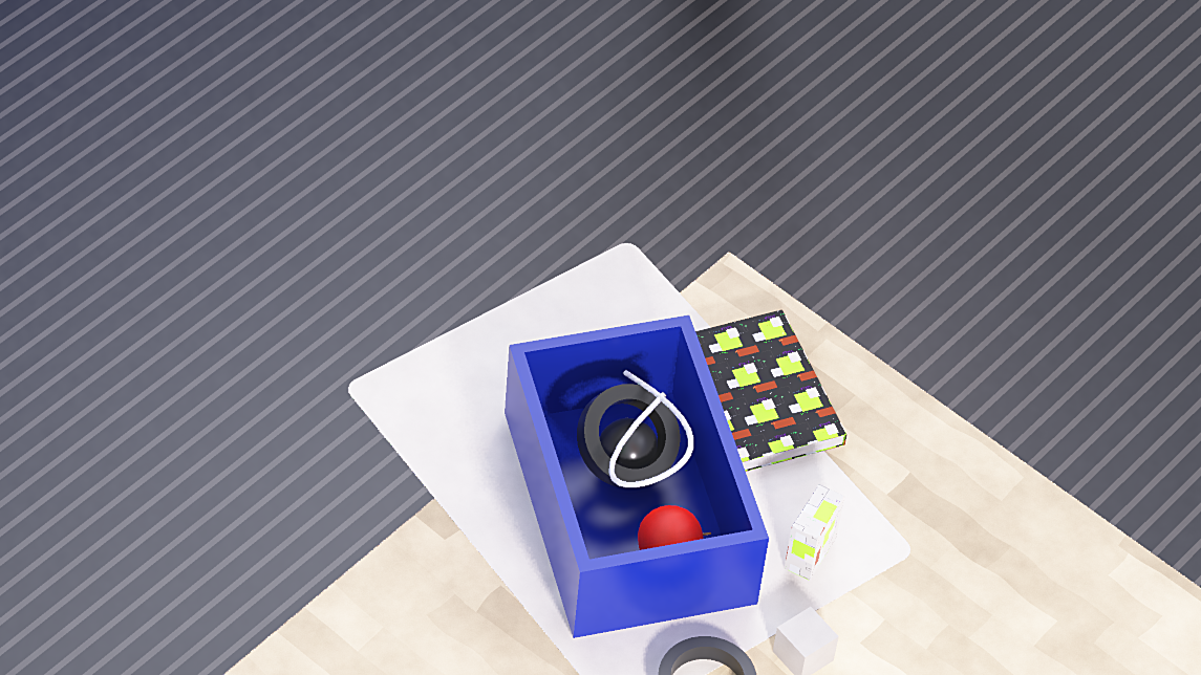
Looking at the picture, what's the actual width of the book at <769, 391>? approximately 0.11 m
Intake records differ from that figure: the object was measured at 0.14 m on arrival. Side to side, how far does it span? 0.14 m
